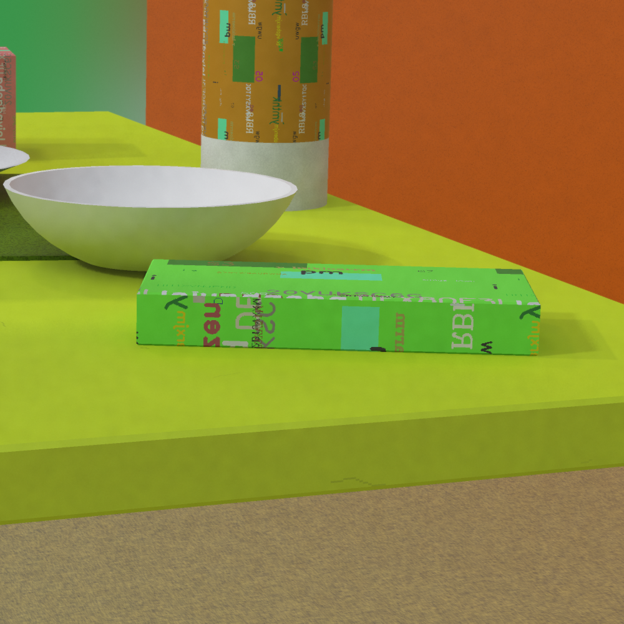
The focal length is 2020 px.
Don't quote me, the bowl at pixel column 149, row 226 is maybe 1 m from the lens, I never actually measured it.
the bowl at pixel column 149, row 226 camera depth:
0.925 m.
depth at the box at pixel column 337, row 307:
0.814 m.
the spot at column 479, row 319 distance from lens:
0.814 m.
